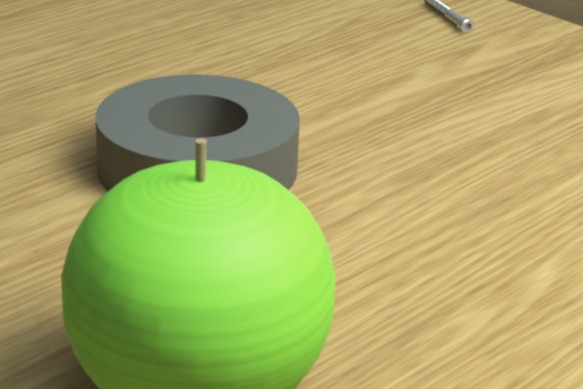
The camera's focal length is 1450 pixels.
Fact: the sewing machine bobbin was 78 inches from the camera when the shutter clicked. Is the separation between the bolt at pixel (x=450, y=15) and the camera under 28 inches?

Yep

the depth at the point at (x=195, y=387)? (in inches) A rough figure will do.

~13 inches

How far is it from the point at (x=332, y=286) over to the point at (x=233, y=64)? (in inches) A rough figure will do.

~9 inches

